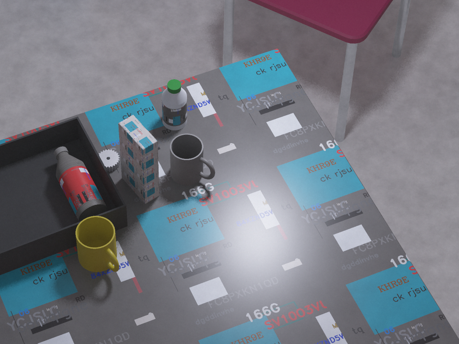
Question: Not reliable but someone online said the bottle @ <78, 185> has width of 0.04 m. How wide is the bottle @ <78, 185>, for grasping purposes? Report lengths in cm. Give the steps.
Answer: Distance from the camera ≈ 299.4 cm
Edge pixels: (62, 189), (89, 175)
Size in the image = √((89 - 62)² + (189 - 175)²) = 30 px
Focal length ≈ 1430 px
Physical size = distance from the camera · size in the image / focal length = 299.4 · 30 / 1430 = 6.3 cm
